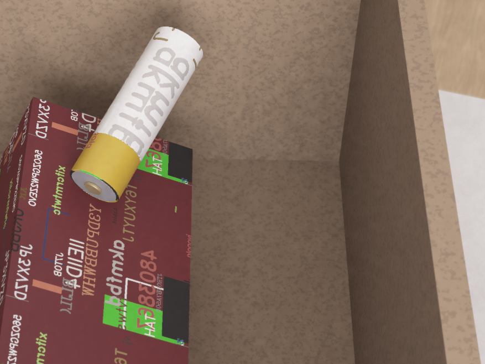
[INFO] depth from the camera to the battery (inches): 20
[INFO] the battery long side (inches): 2.9
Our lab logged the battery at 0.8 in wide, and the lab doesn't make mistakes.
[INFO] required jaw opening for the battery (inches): 0.8
